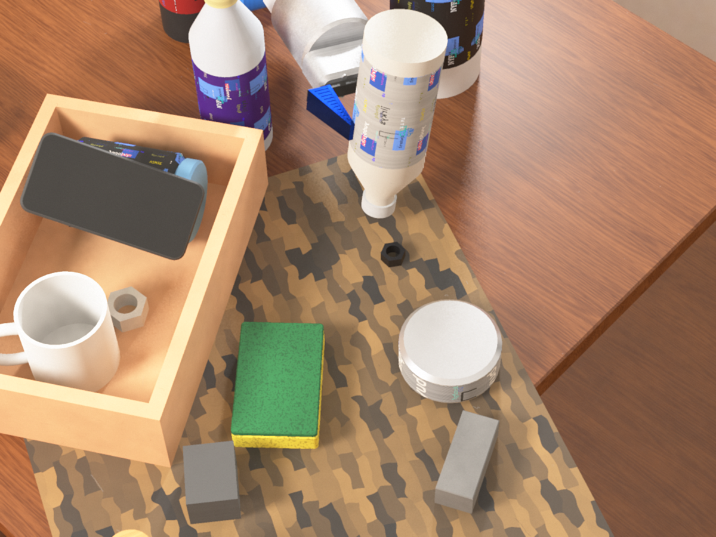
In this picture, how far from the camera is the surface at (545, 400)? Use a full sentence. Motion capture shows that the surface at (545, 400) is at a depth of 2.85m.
The z-distance from the camera to the surface at (545, 400) is 2.85m.
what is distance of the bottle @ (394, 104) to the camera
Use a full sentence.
The range from the camera to the bottle @ (394, 104) is 1.608m.
